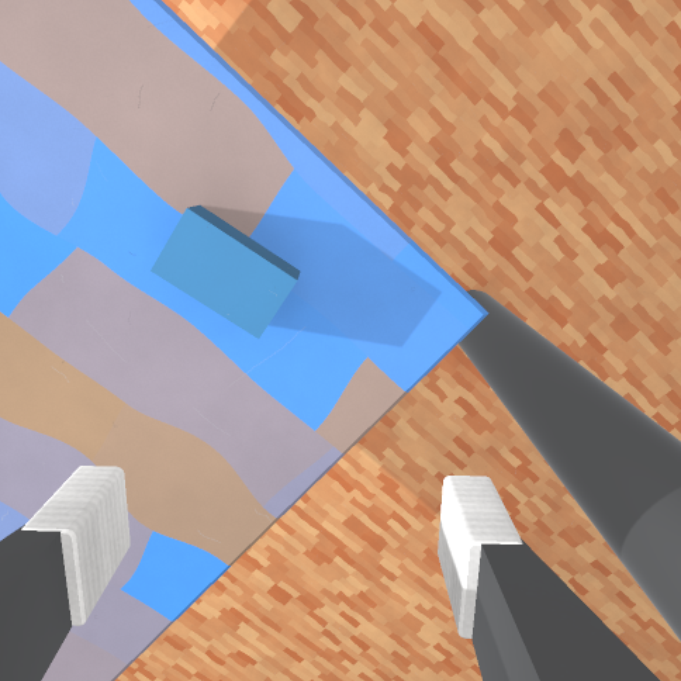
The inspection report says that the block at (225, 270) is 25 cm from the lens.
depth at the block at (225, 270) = 25 cm.
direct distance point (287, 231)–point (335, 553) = 116.2 cm.
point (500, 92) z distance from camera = 104.4 cm.
